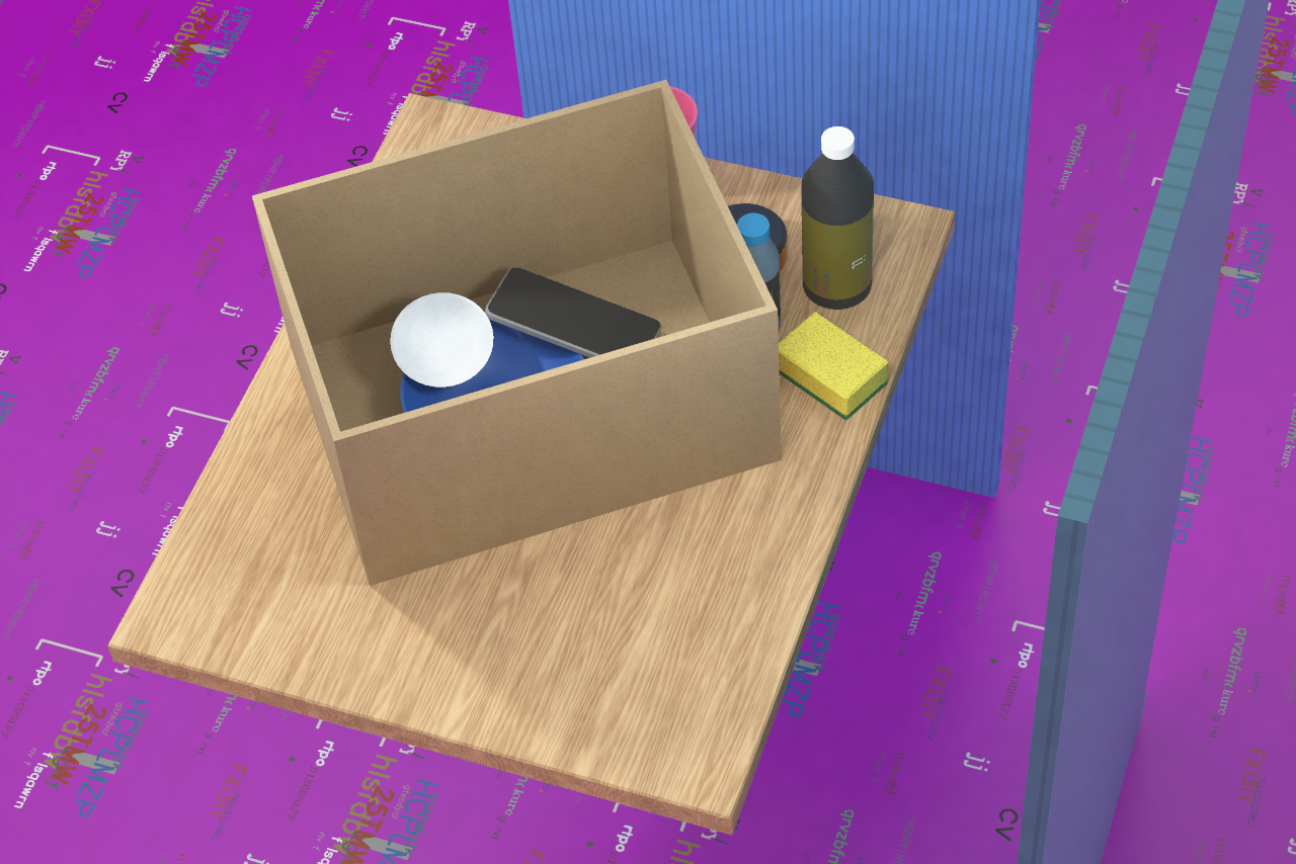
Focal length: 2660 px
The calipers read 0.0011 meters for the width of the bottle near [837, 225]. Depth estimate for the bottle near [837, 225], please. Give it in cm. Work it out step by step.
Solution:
0.0011 meters can't be right, so I'll go by the picture.
Real span ≈ 6.7 cm
Opposite edges: (802, 218), (873, 218)
Apparent span = 873 - 802 = 71 px
Depth = focal length × real span / apparent span = 2660 × 6.7 / 71 = 251.0 cm
